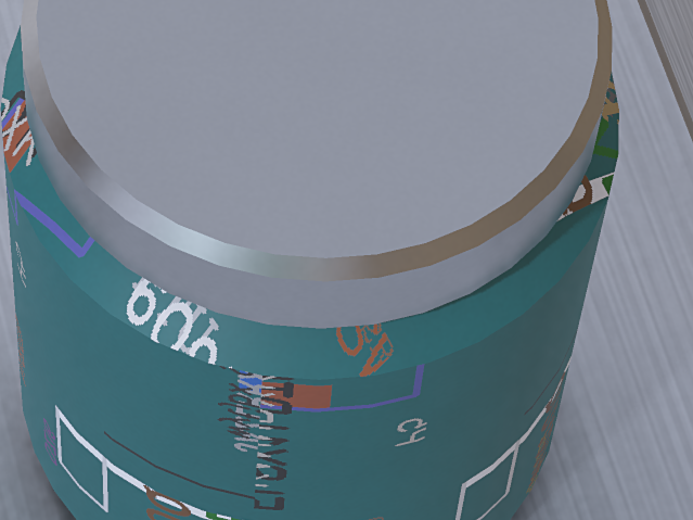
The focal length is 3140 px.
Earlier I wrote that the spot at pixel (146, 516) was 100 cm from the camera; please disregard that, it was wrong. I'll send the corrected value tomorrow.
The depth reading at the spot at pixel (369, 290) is 37 cm.
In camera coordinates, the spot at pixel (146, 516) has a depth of 43 cm.
